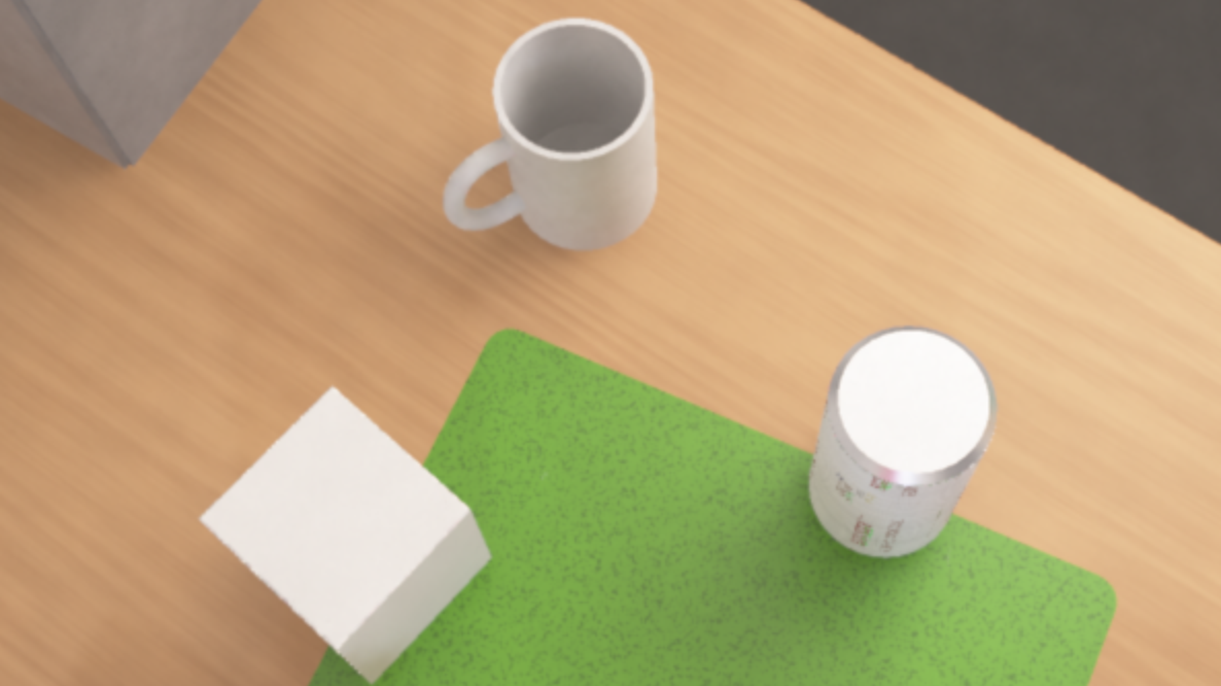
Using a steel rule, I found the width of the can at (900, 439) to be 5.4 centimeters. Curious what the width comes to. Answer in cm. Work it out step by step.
Actual span = 5.4 cm (from the question)
Answer: 5.4 cm
